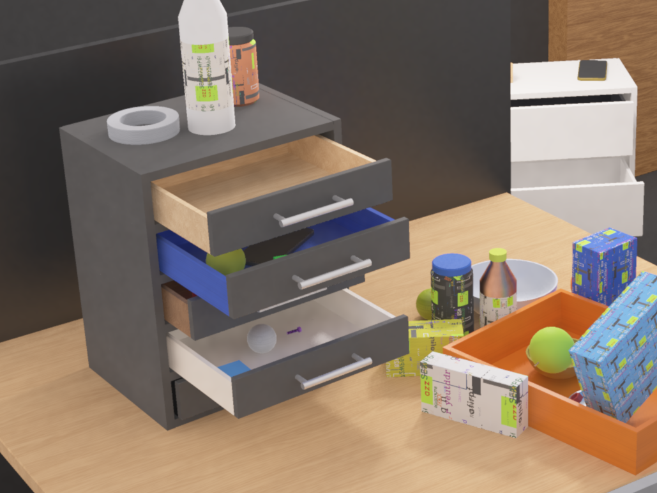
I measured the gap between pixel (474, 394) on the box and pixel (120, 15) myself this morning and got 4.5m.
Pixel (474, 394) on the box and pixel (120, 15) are 4.5m apart.
